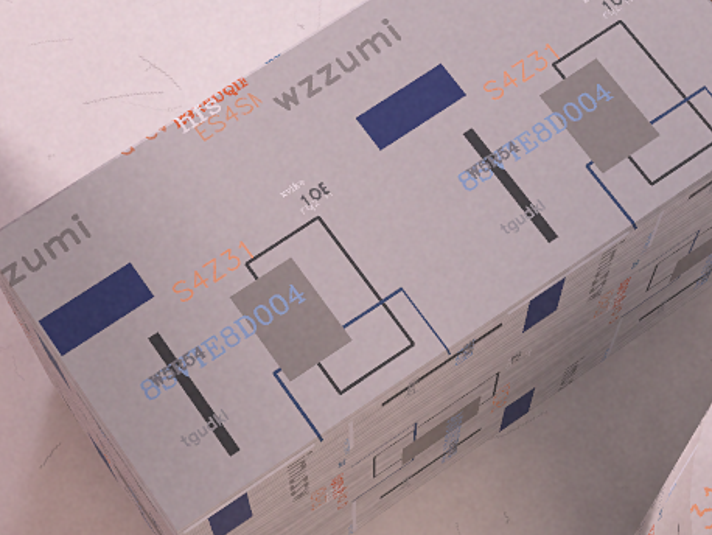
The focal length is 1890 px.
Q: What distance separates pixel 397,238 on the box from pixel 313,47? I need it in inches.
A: 1.4
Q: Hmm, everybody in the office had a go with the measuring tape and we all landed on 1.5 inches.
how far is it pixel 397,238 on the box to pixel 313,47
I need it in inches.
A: 1.5
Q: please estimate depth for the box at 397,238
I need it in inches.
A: 12.3
